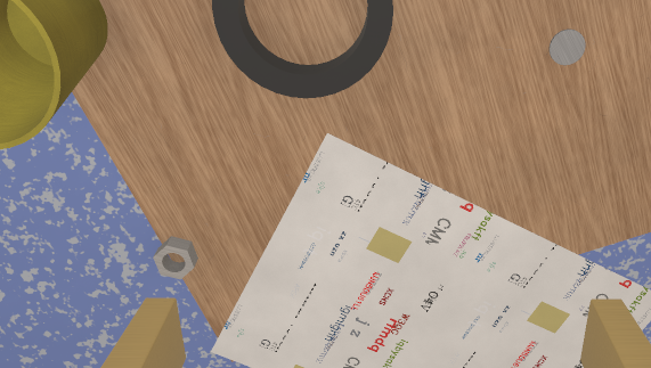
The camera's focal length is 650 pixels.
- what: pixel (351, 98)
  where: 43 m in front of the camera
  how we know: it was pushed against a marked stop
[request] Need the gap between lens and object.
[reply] About 43 centimeters, going by the photo. Is 43 m a typo?
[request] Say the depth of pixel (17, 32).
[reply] approx. 42 centimeters
